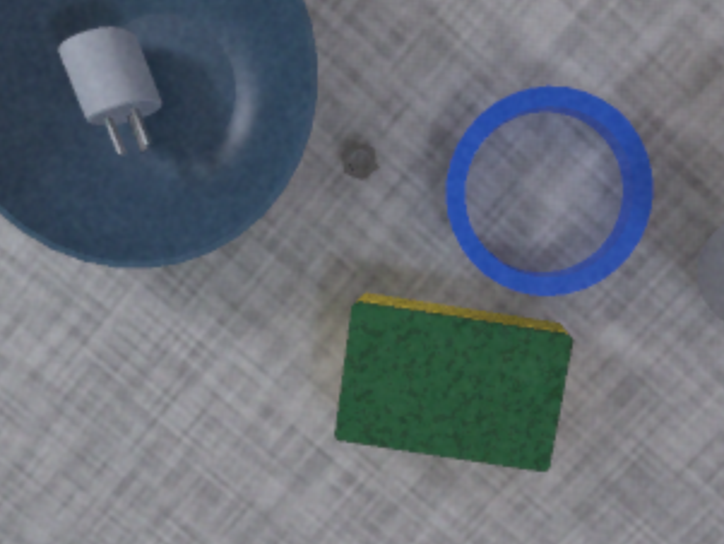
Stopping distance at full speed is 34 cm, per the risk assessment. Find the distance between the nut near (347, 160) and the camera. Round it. Approximately 38 cm.
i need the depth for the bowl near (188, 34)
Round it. The camera is 38 cm from the bowl near (188, 34).
